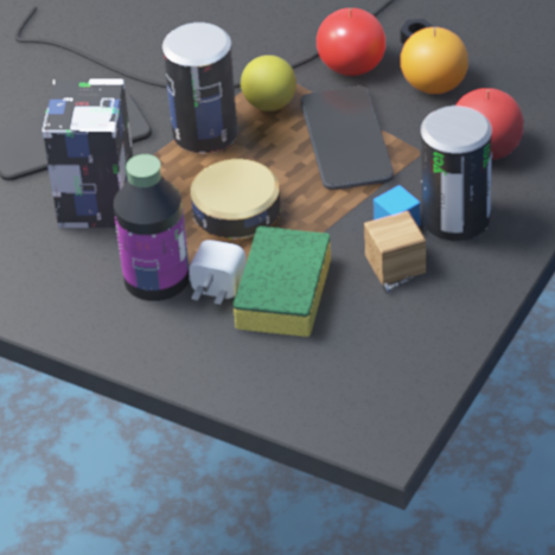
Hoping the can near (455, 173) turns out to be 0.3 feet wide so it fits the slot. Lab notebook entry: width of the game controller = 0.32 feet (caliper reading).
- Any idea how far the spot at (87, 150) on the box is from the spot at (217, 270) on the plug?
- 0.6 feet.
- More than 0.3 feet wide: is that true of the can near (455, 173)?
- Nope.
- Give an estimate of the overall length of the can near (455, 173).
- 0.4 feet.
